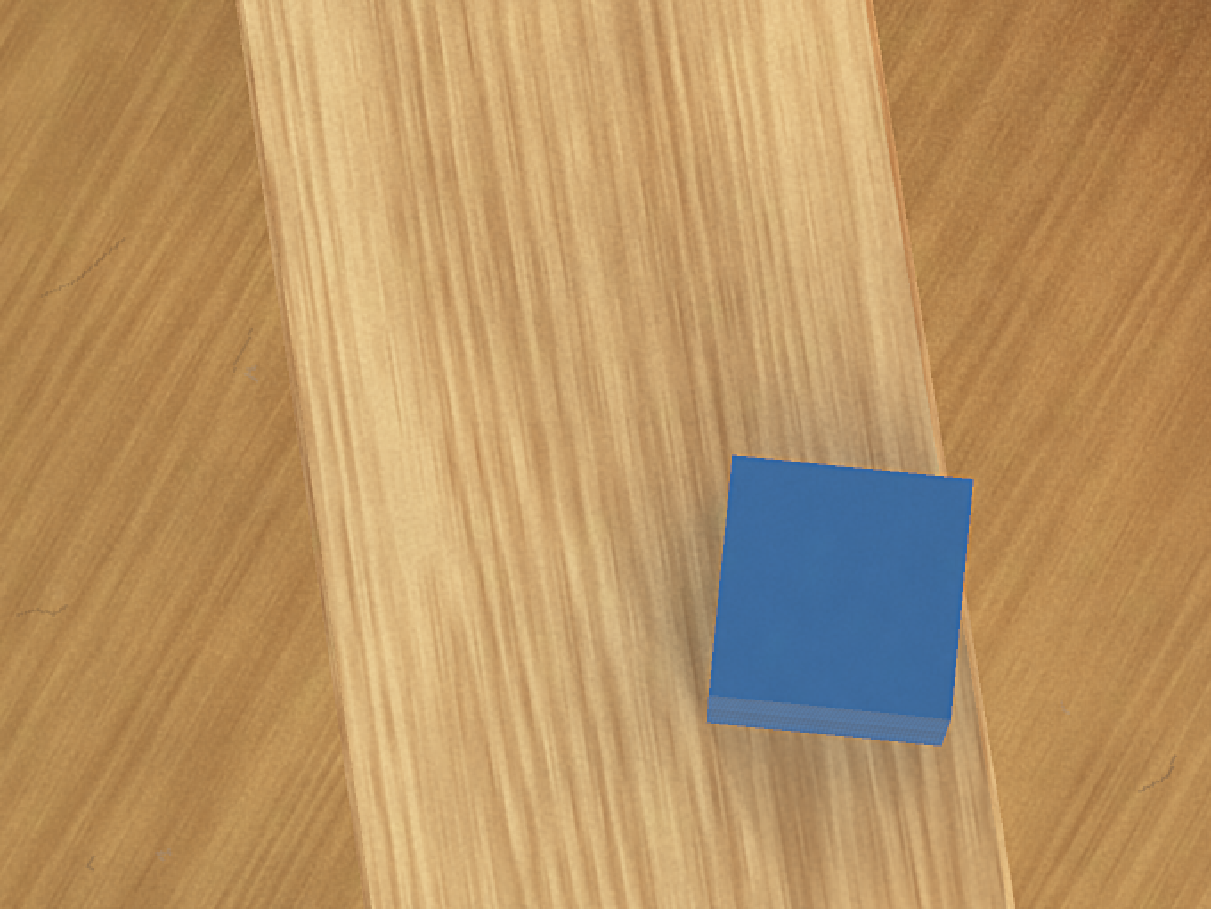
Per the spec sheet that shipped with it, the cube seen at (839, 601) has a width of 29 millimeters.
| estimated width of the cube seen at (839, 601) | 29 millimeters |
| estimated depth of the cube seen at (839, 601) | 888 millimeters |
